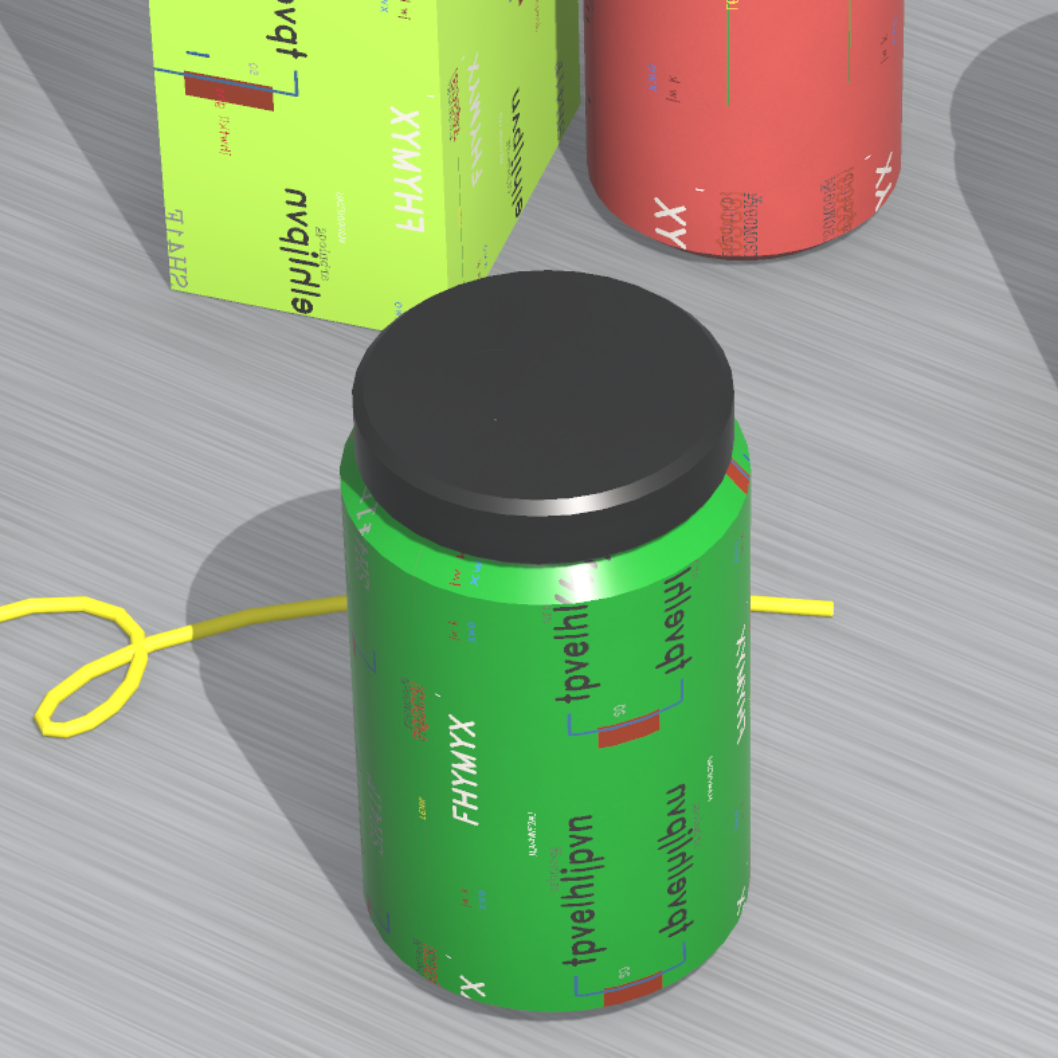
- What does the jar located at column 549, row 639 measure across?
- 72 mm
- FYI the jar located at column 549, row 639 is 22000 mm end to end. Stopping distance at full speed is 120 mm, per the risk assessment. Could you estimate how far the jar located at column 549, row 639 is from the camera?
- 1092 mm
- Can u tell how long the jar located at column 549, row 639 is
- I think there's been a mix-up: it looks like 139 mm, not 22000 mm.
